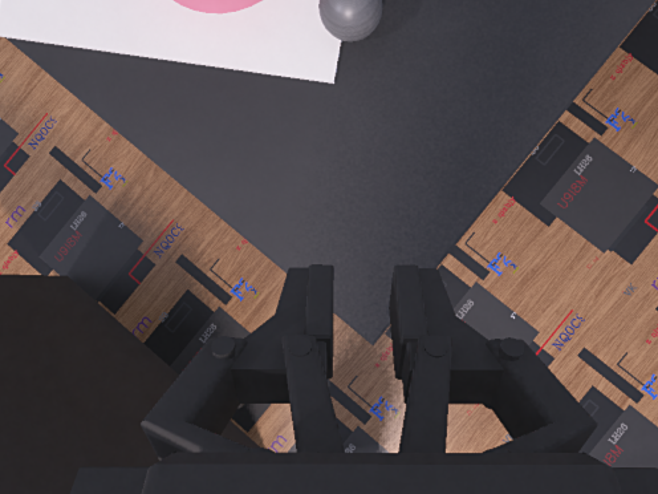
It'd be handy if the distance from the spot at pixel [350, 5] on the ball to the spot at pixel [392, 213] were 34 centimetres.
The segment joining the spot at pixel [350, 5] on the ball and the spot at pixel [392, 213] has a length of 13 centimetres.
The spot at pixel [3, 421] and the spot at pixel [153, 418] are 63 centimetres apart.
